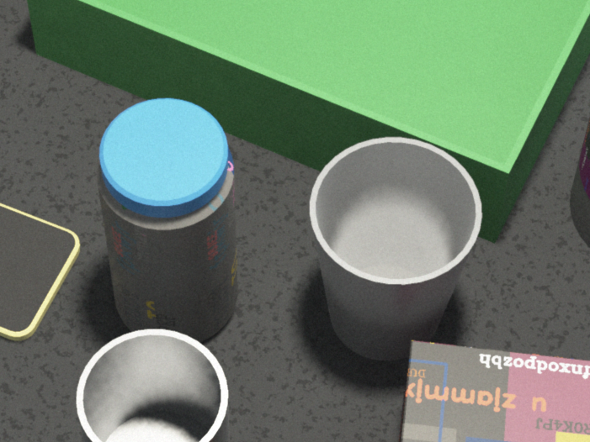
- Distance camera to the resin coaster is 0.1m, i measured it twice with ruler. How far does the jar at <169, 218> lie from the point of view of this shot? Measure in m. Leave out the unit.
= 0.933
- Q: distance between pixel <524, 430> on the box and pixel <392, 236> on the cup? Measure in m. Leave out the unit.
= 0.156
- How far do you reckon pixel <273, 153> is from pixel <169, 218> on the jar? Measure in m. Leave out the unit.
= 0.193
